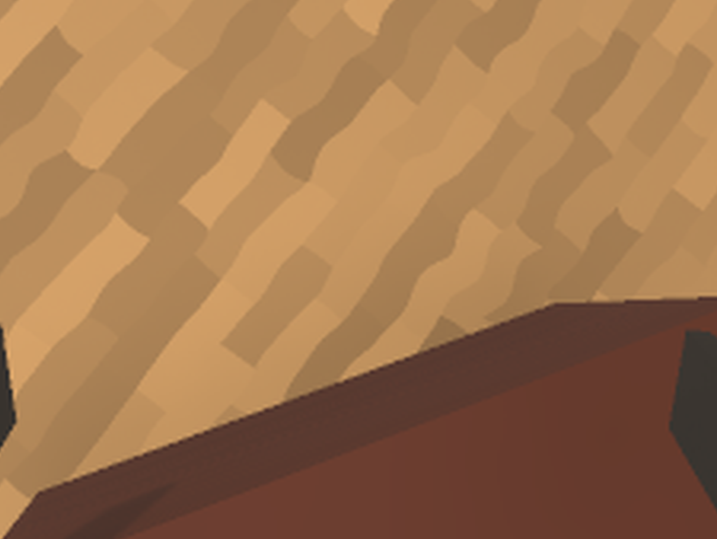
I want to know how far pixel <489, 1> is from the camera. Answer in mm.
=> That's 192 millimetres.
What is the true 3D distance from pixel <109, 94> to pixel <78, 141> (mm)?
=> Around 12 millimetres.
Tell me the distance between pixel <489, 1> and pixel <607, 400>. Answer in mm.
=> Just about 108 millimetres.
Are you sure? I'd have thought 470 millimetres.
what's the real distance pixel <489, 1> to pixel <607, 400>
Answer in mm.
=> Roughly 108 millimetres.
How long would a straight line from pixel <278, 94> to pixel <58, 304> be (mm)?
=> approx 63 millimetres
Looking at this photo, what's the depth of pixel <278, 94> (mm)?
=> That's 181 millimetres.
